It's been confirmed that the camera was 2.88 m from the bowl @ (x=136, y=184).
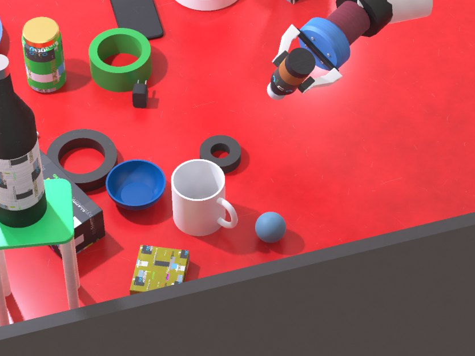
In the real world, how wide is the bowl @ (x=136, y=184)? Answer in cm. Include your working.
Depth ≈ 288.0 cm (as stated)
Edge pixels: (105, 184), (165, 184)
Apparent span = 165 − 105 = 60 px
Focal length ≈ 1800 px
True span = depth × apparent span ÷ focal length = 288.0 × 60 ÷ 1800 = 9.6 cm
